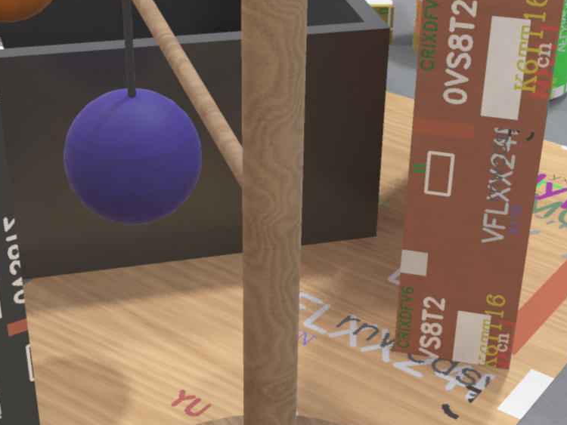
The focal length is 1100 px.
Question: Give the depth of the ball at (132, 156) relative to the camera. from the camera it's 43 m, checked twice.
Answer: About 42.9cm, going by the photo. Is 43 m a typo?

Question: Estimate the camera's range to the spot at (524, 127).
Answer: 43.5cm

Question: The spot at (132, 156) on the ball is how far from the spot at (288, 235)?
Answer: 13.2cm

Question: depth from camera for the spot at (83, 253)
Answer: 55.4cm

